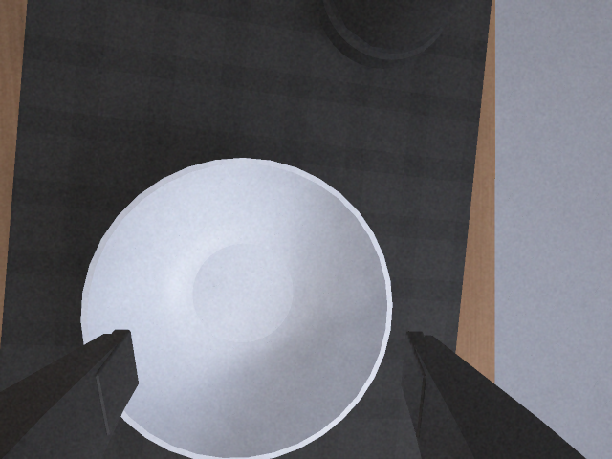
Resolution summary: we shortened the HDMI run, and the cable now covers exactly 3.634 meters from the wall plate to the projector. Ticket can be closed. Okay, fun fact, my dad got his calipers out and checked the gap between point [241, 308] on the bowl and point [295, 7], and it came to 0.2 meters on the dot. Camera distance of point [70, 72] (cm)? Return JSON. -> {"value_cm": 25.6}
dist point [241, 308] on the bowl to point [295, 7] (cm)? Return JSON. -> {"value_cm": 20}
